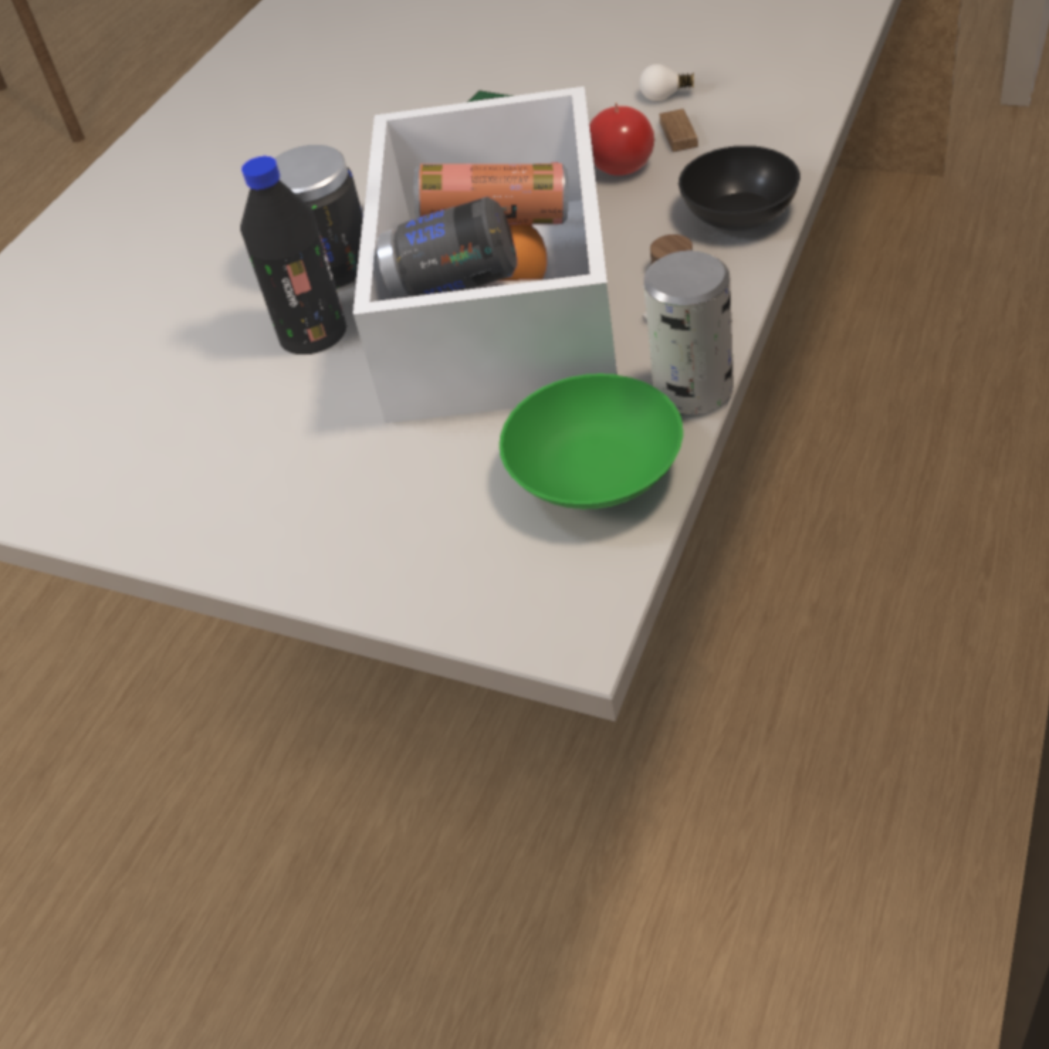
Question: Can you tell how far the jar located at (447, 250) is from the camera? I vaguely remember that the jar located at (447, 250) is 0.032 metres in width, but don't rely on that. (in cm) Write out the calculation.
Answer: True span ≈ 6.3 cm
Edges: (434, 214), (458, 290)
Span in the image = √((458 - 434)² + (290 - 214)²) = 80 px
Focal length ≈ 1310 px
Depth = focal length × true span / span in the image = 1310 × 6.3 / 80 = 103.2 cm
